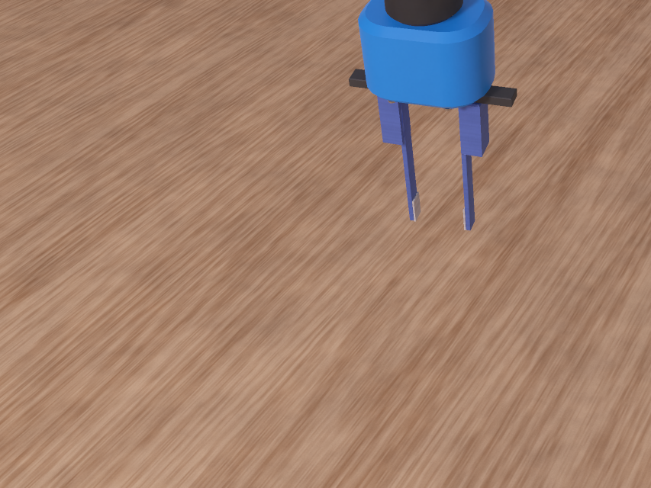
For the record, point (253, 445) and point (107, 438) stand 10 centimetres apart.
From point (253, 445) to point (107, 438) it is 10 centimetres.
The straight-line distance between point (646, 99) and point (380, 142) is 28.5 centimetres.
